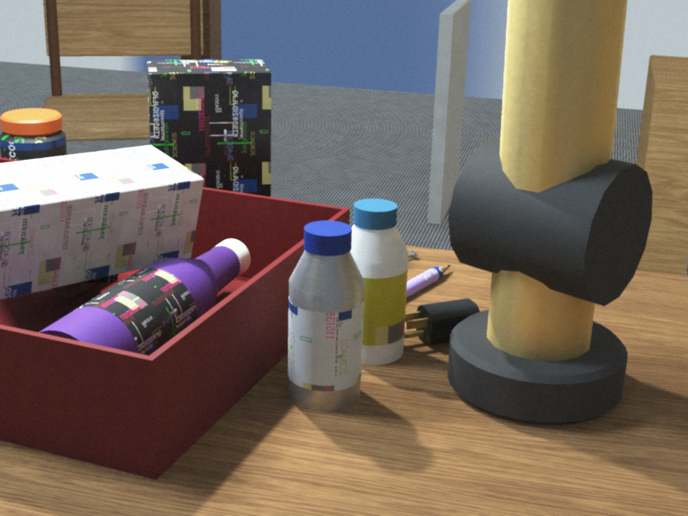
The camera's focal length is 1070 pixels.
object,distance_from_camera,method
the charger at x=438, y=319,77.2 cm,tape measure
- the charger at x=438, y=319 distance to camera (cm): 77.2
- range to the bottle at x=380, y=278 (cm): 72.8
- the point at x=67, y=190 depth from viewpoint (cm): 71
